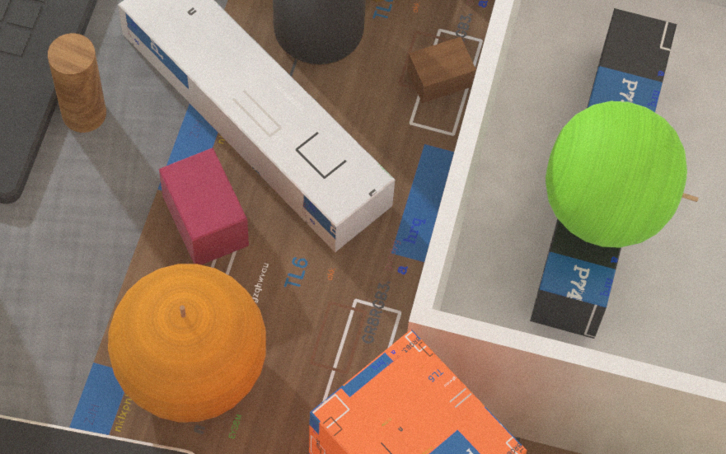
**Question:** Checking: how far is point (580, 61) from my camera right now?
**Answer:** 43 inches

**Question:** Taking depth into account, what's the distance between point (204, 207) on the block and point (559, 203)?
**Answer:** 8 inches

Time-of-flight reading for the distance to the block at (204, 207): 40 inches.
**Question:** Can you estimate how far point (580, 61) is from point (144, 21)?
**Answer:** 10 inches

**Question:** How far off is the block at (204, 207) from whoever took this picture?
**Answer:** 40 inches

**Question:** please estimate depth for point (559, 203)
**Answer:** 38 inches

